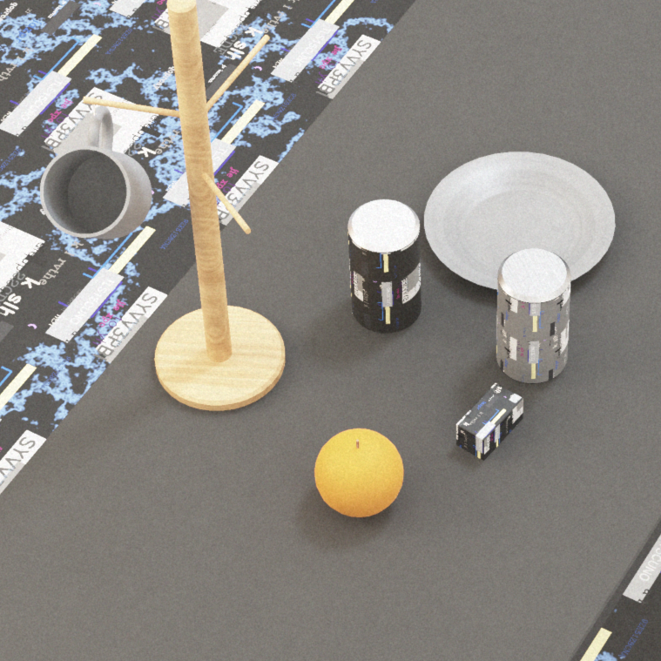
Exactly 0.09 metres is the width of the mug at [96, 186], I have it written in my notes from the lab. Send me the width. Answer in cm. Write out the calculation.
Real span: about 9.0 cm (from the question)
Answer: 9.0 cm
